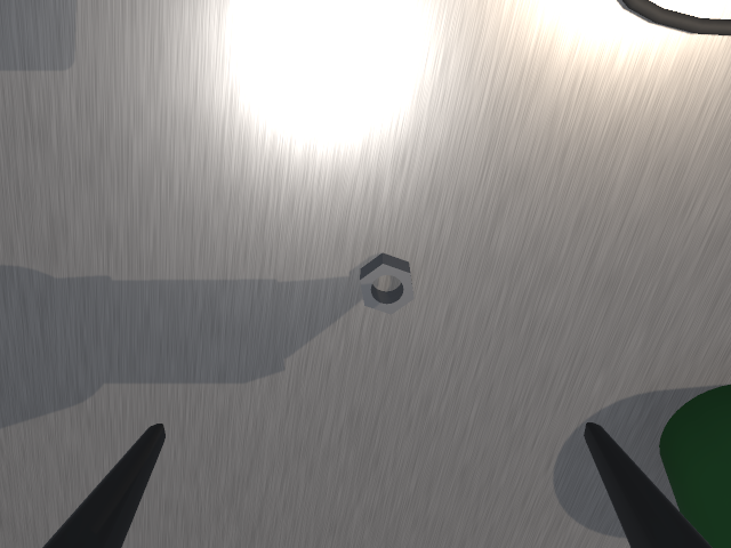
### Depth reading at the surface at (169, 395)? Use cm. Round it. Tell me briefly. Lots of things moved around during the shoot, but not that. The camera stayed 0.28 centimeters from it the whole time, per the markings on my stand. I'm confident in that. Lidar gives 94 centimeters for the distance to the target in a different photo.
I think there's been a mix-up: it looks like 27 centimeters, not 0.28 centimeters.

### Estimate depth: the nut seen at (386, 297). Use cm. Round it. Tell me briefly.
24 centimeters, roughly.

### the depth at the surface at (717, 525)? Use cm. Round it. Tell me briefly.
22 centimeters, roughly.

